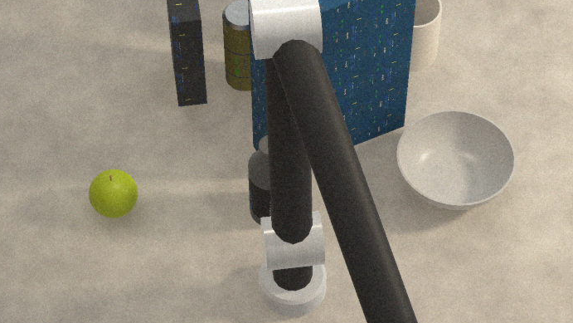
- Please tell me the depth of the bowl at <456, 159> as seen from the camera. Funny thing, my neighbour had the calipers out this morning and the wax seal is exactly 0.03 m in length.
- 1.96 m
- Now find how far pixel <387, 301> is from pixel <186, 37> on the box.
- 0.57 m
